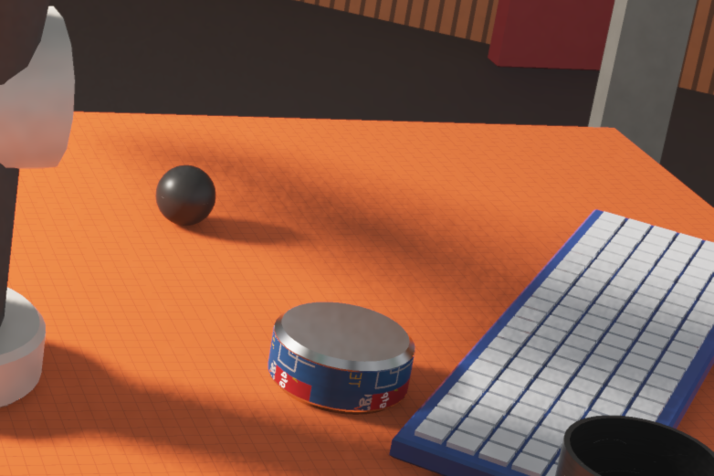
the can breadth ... 83mm
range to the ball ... 1320mm
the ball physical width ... 42mm
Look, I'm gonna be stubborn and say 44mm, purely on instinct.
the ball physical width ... 42mm
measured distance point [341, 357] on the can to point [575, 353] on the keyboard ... 177mm
